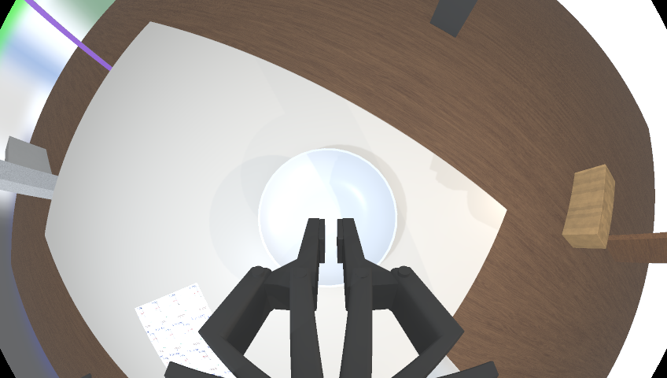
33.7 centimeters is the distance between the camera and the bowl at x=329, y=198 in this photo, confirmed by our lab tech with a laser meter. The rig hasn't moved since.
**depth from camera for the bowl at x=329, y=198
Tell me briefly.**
The camera sees the bowl at x=329, y=198 at a depth of 33.7 centimeters.

